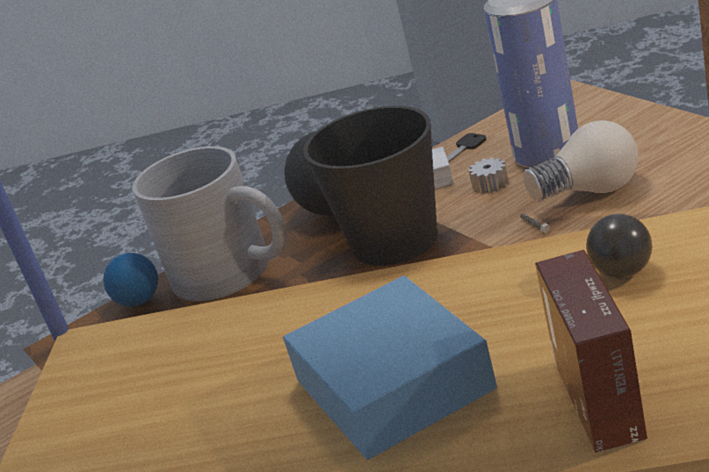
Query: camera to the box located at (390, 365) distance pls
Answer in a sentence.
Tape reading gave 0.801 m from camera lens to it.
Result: It's 0.801 m.
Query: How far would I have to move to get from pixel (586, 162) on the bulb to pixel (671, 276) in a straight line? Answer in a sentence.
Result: I get 0.169 m.
